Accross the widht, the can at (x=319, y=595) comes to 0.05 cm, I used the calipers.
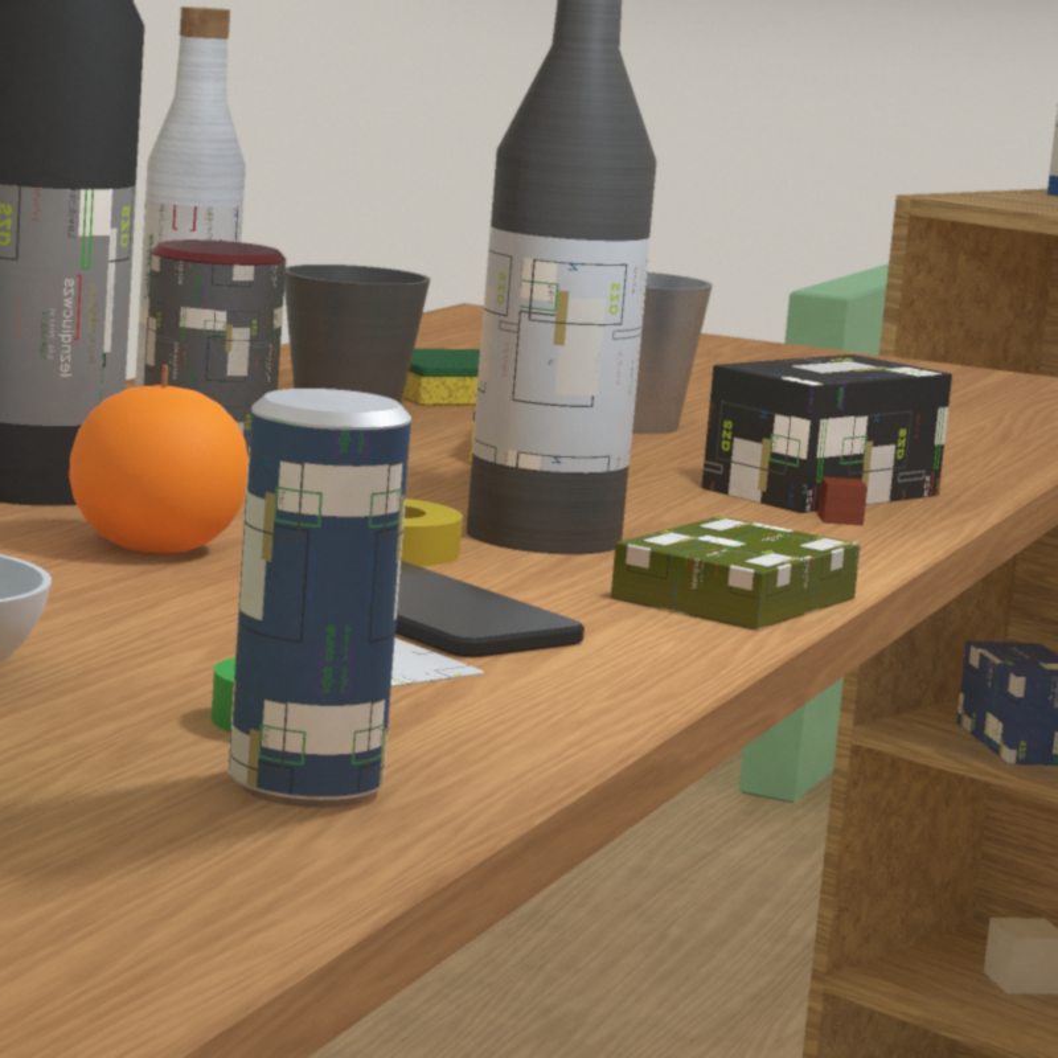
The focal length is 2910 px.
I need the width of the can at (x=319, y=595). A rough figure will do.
It looks closer to 0.05 meters, so I'd double-check that 0.05 cm.

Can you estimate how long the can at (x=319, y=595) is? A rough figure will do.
0.14 meters

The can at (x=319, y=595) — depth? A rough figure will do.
0.95 meters

